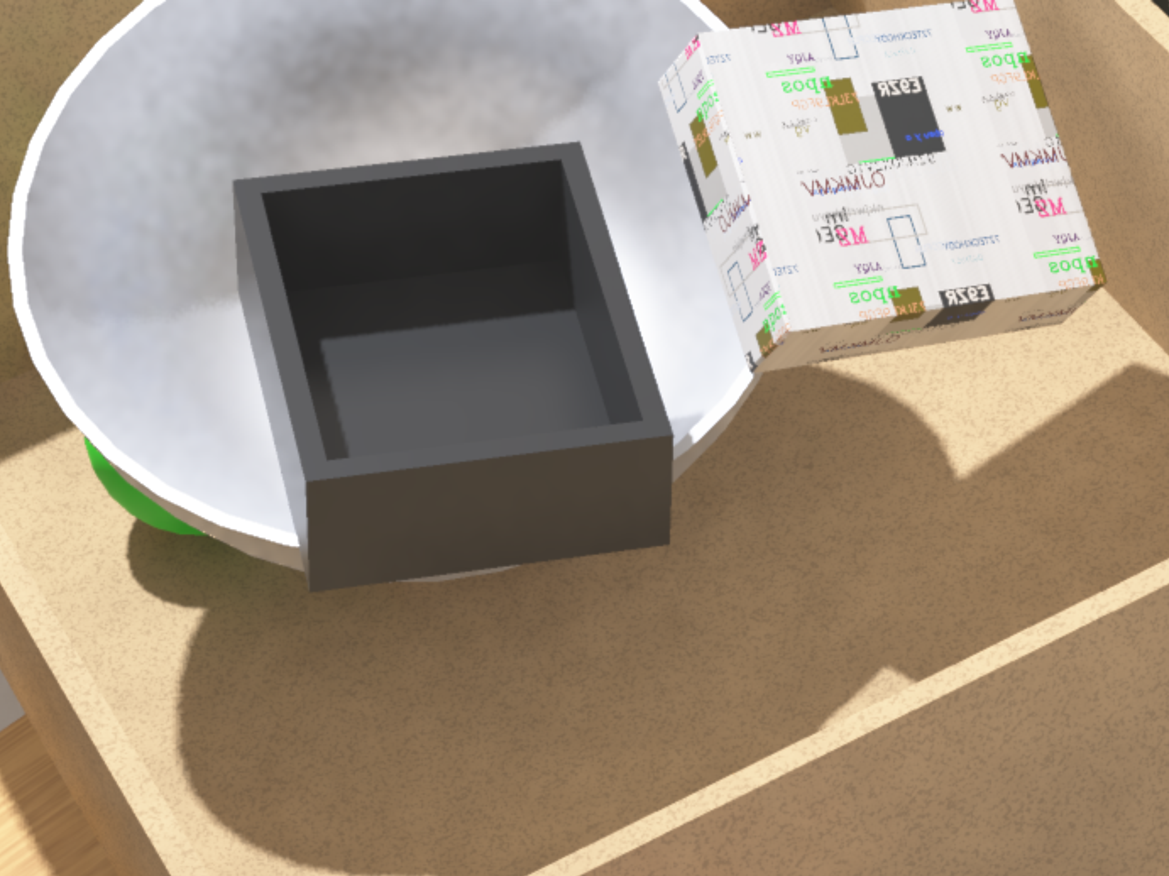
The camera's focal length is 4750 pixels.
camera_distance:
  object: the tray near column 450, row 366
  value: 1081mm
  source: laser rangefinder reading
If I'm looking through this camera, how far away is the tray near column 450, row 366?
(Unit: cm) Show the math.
Distance from the camera ≈ 108.1 cm (from the question)
No estimate is needed, so the answer is 108.1 cm.
